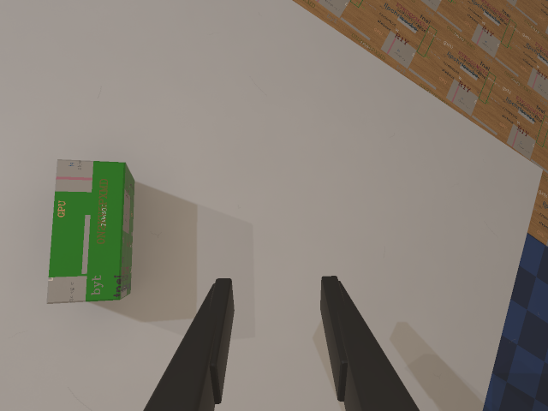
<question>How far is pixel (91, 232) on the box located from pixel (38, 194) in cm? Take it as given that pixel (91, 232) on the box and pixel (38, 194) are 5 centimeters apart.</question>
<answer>5 centimeters</answer>
